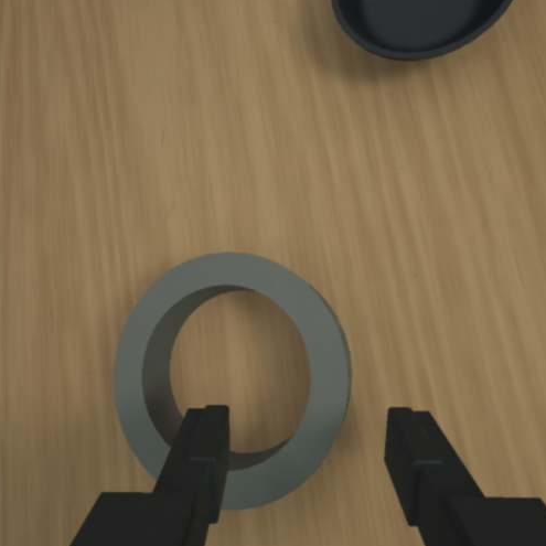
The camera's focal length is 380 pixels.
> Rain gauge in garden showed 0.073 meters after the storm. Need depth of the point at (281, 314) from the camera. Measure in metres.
0.183 m
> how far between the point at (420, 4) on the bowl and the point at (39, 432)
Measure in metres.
0.293 m
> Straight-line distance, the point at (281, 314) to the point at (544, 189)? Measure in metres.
0.127 m
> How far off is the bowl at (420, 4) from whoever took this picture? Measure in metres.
0.184 m
